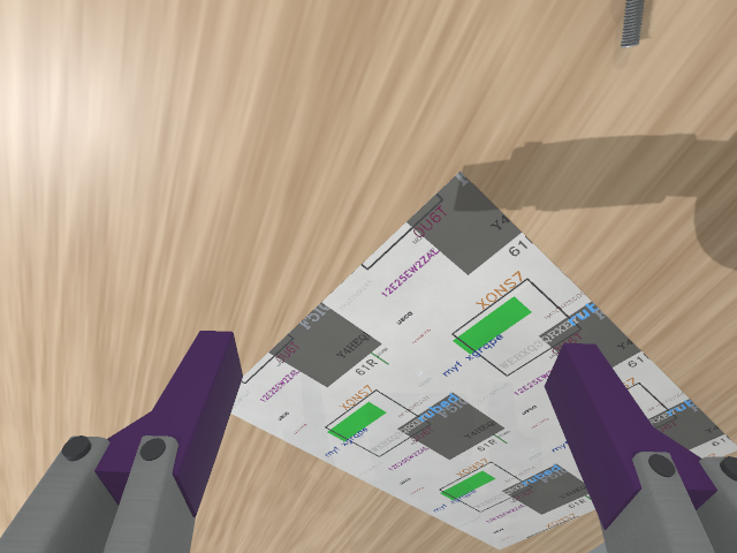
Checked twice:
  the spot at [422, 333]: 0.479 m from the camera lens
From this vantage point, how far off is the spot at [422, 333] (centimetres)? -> 47.9 centimetres, as you mentioned.
